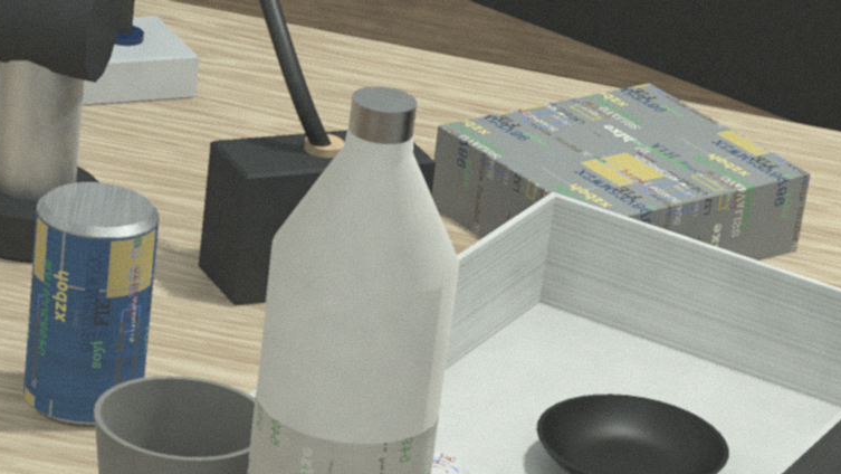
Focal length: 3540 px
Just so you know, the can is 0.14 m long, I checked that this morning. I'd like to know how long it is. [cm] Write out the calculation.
Actual size = 14.0 cm (given)
So the length is 14.0 cm.
